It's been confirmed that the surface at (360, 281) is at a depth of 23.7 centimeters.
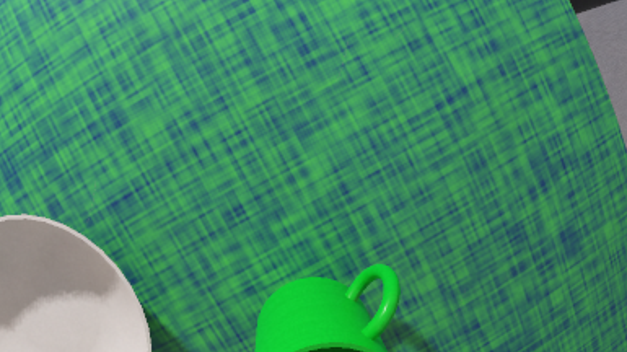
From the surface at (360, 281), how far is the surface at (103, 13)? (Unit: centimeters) 20.6 centimeters.
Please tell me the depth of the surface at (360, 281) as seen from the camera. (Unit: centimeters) 23.7 centimeters.
